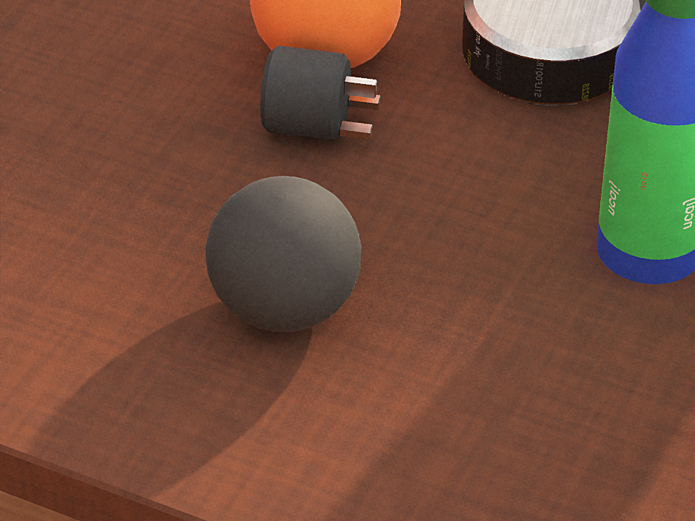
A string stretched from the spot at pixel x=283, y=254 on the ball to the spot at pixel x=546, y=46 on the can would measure 207 millimeters.
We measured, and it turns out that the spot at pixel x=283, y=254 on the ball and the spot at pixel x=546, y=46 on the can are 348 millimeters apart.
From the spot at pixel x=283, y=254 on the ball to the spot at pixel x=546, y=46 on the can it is 348 millimeters.
